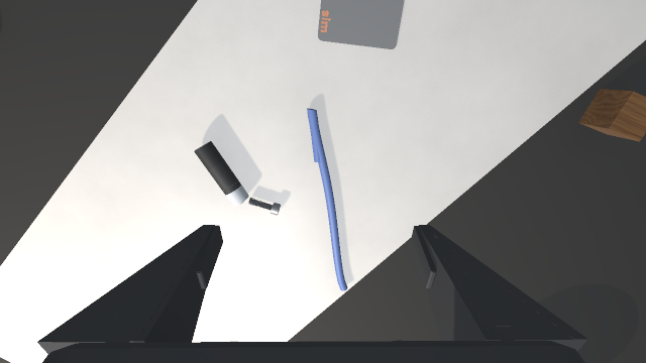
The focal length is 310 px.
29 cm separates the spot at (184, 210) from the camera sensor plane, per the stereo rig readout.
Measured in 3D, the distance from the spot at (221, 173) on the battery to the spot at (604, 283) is 41 cm.
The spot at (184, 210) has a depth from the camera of 29 cm.
